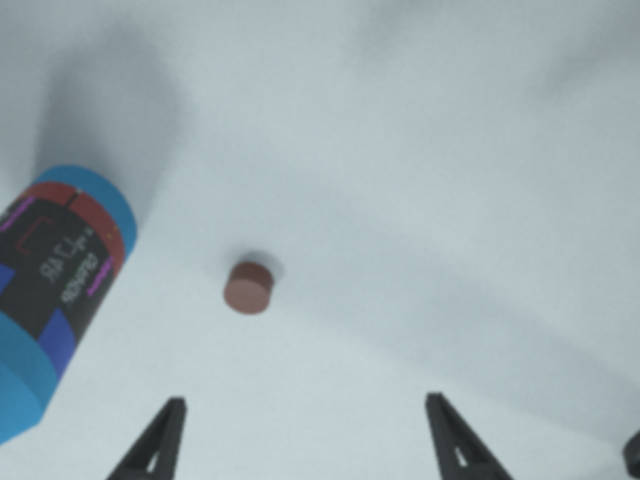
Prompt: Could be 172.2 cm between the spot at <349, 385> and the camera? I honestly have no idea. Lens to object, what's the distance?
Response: 25.7 cm

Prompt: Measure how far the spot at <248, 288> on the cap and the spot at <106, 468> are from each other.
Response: 33.7 cm

